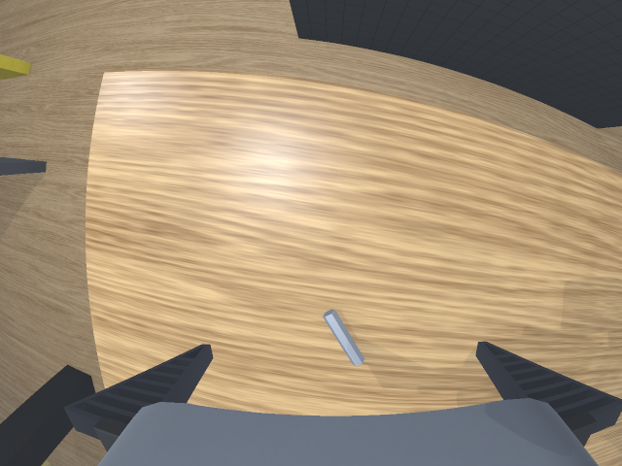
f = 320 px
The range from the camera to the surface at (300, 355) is 7.9 inches.
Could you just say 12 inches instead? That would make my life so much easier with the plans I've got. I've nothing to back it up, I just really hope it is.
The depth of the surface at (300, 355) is 7.9 inches.
